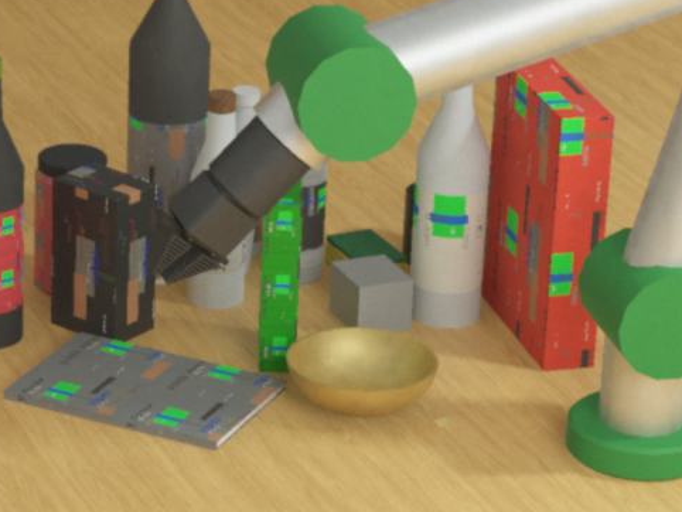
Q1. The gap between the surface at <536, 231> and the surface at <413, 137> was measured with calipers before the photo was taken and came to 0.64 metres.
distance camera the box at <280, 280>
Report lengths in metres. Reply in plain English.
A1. 3.25 metres.

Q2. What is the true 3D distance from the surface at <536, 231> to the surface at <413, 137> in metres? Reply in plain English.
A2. I get 0.64 metres.

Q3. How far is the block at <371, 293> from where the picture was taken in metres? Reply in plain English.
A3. That's 3.37 metres.

